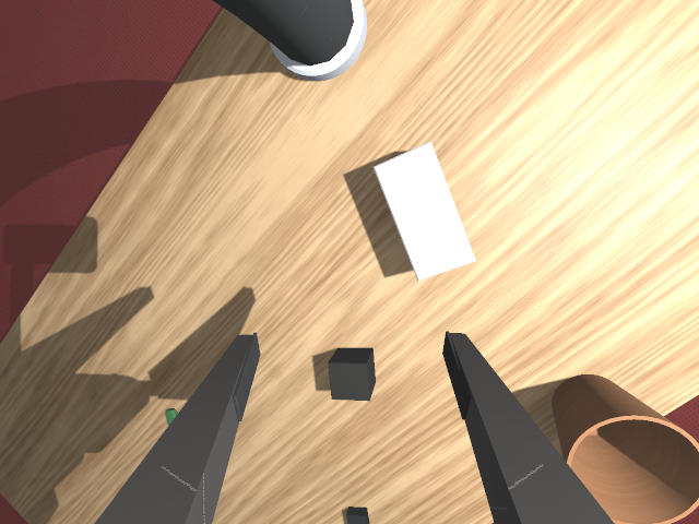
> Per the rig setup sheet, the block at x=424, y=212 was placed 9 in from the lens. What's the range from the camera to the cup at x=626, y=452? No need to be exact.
Depth: 10 in.
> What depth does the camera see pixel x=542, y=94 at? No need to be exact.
9 in from the camera.
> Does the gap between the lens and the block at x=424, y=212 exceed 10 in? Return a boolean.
false
